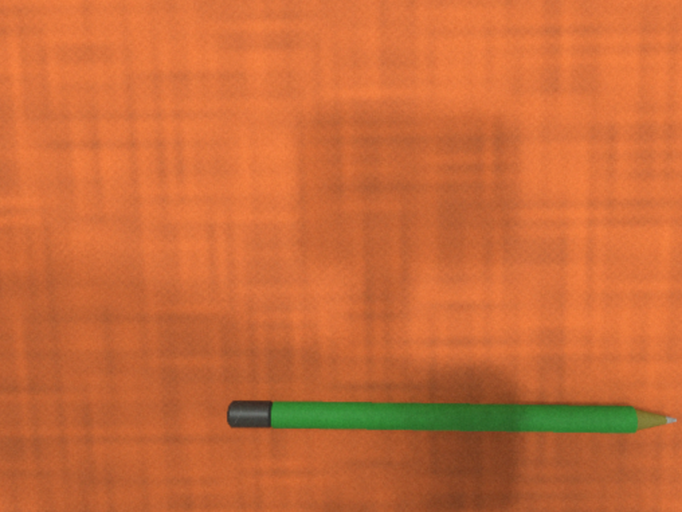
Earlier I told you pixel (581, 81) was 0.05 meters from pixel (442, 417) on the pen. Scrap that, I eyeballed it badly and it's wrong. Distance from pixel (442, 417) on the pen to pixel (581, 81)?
The segment joining pixel (442, 417) on the pen and pixel (581, 81) has a length of 0.106 meters.
